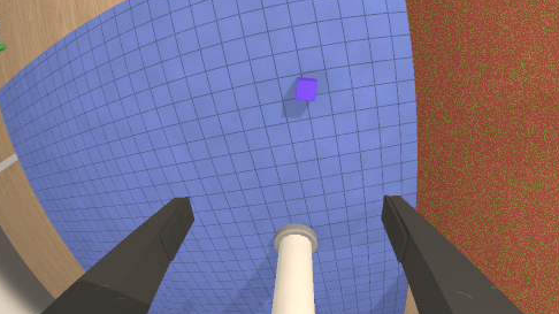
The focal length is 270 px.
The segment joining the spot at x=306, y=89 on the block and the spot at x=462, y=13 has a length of 0.63 m.
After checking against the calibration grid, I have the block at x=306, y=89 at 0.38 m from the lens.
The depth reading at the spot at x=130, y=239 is 0.09 m.
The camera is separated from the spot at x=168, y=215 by 0.11 m.
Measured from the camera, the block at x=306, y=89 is 0.38 m away.
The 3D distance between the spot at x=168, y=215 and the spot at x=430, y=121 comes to 1.18 m.
